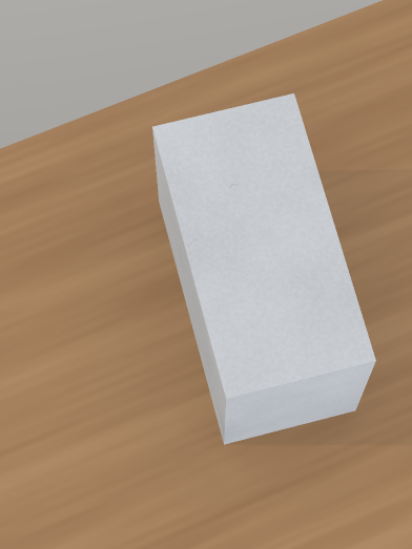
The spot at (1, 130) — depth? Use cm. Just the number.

150.9

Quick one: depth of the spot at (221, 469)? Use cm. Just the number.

32.8

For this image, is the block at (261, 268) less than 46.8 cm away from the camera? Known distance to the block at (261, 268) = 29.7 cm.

yes

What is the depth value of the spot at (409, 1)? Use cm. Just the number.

36.5

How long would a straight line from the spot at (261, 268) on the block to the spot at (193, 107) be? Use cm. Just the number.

7.2

